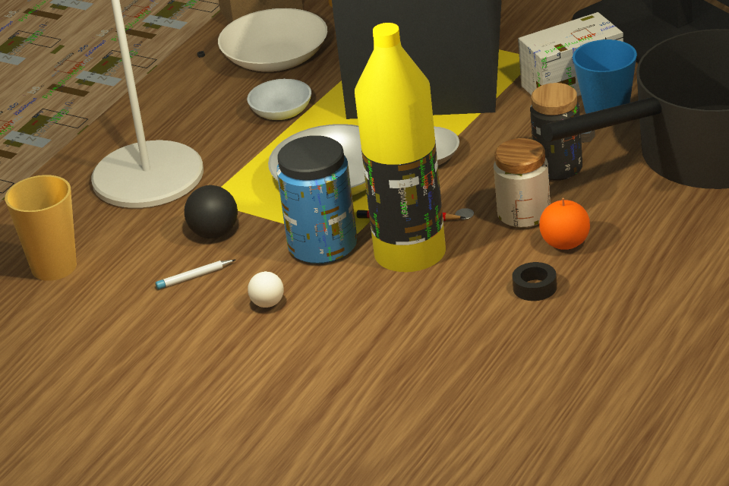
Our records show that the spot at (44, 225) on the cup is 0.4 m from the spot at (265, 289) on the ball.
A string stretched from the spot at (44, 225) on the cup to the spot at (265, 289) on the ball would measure 0.4 m.
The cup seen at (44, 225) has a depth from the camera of 3.79 m.
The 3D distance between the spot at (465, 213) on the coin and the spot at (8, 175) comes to 2.93 m.
